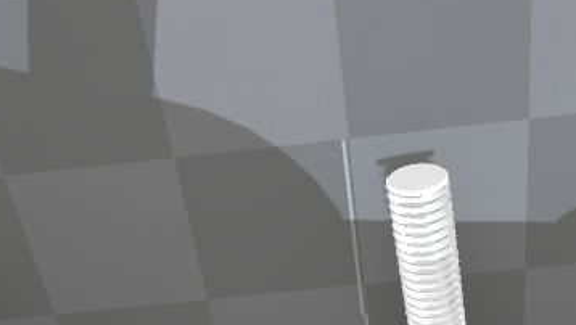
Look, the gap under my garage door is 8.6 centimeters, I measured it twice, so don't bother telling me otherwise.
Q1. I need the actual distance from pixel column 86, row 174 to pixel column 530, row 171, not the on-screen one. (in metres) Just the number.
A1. 0.074

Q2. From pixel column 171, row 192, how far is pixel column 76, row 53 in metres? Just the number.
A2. 0.027

